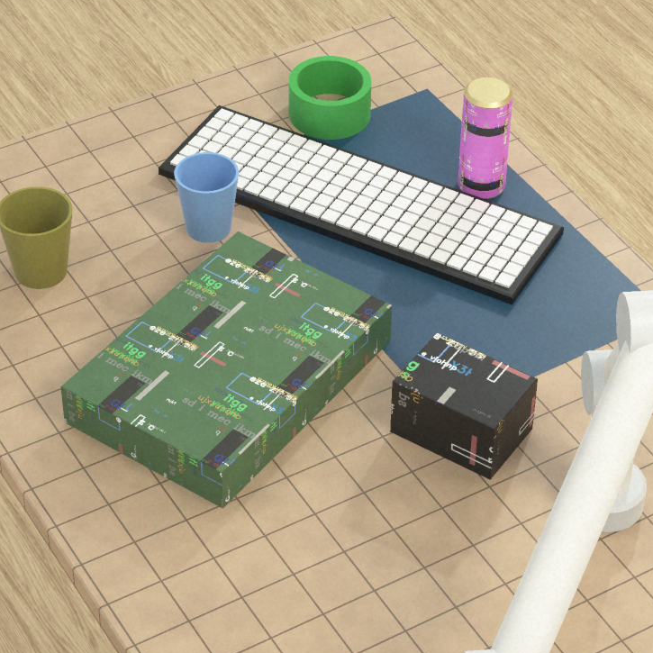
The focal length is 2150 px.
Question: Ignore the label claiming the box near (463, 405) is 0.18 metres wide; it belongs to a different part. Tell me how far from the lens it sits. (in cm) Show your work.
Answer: Real size ≈ 14.0 cm
Opposite edges: (399, 374), (526, 435)
Size in pixels = √((526 - 399)² + (435 - 374)²) = 141 px
Distance from the camera = focal length · real size / size in pixels = 2150 · 14.0 / 141 = 213.5 cm
